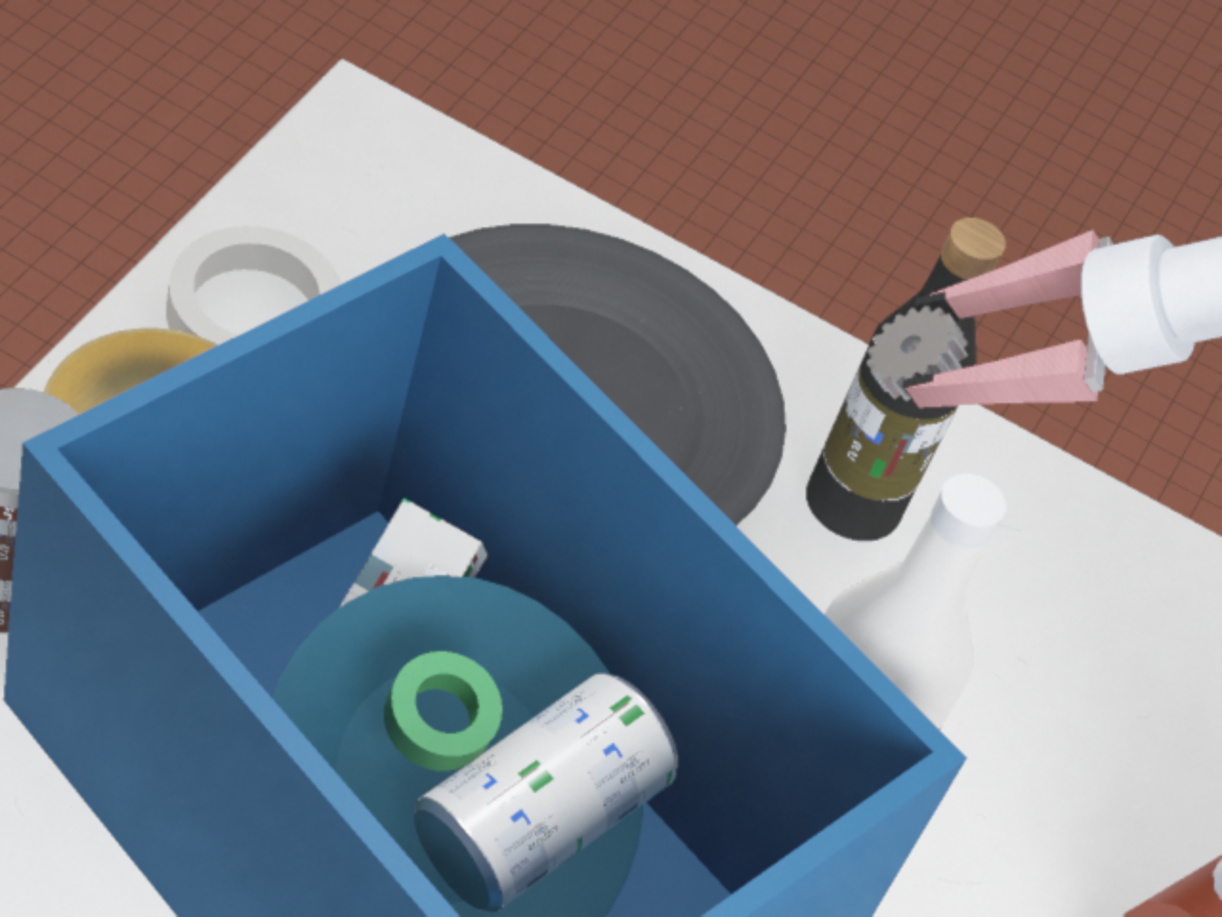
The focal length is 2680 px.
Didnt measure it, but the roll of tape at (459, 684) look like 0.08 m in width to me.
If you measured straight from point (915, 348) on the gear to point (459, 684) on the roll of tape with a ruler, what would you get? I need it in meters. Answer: The straight-line distance between point (915, 348) on the gear and point (459, 684) on the roll of tape is 0.3 m.
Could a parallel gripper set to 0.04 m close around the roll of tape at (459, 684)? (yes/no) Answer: No.
